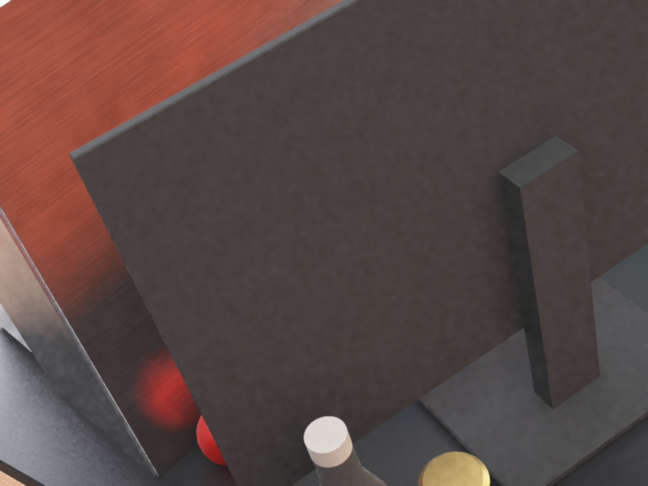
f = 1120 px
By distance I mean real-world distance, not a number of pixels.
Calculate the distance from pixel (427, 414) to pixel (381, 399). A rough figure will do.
About 15 cm.
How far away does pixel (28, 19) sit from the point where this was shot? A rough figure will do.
The camera is 77 cm from pixel (28, 19).
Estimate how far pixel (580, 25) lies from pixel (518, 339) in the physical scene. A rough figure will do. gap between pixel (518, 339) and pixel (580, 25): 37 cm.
The stated value is 37 cm.
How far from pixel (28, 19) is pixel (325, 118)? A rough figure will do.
I get 23 cm.
